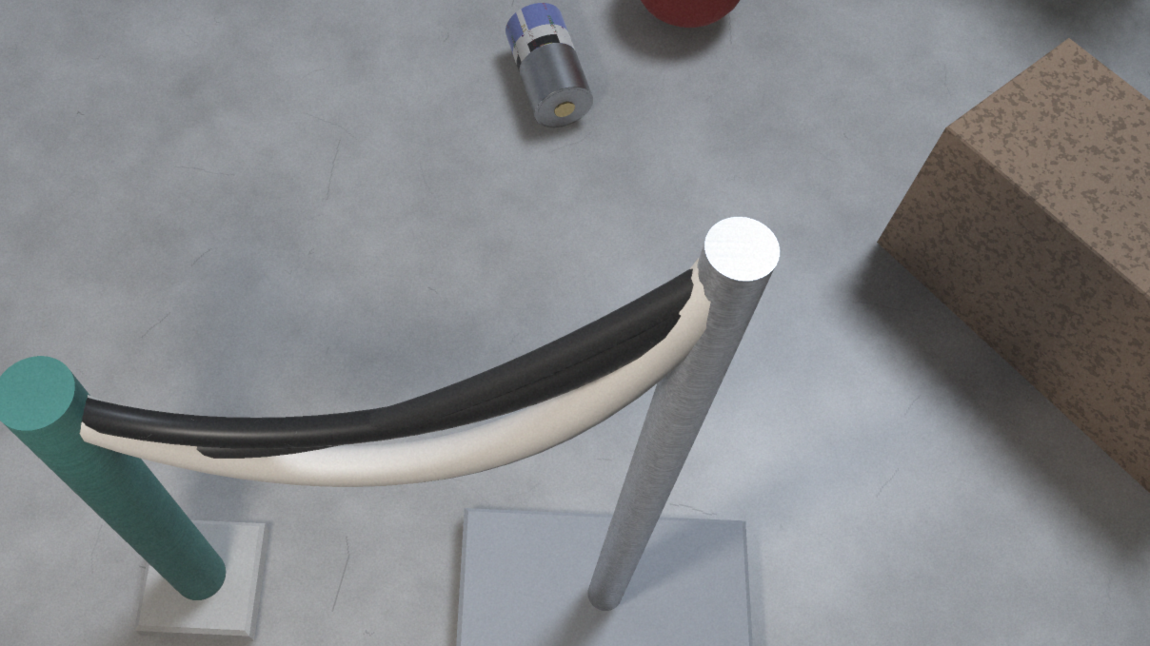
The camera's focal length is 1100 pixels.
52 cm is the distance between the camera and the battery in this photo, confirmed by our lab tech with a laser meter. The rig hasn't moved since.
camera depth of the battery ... 52 cm
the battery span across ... 2.8 cm
